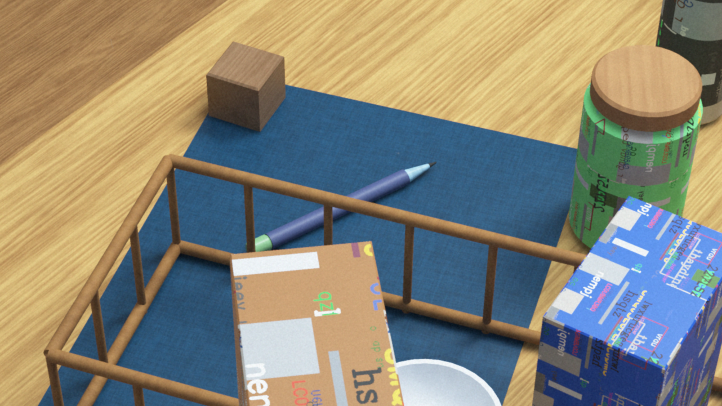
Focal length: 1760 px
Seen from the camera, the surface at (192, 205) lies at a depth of 112.4 cm.
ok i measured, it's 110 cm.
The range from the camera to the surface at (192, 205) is 110 cm.
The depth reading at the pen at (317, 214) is 108.1 cm.
